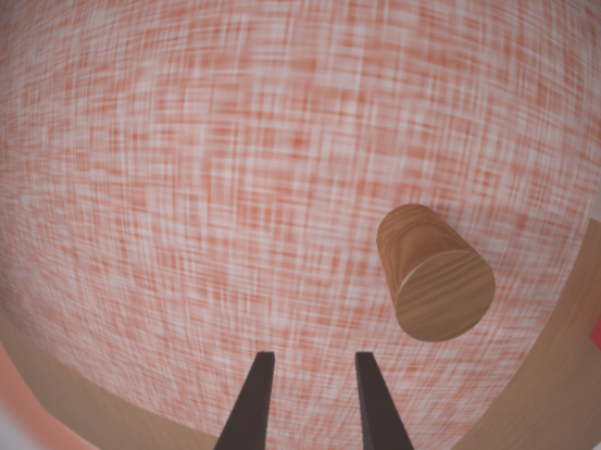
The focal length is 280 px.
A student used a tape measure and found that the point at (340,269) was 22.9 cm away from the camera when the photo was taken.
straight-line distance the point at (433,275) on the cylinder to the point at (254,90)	17.5 cm
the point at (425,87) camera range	17.4 cm
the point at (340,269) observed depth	22.9 cm
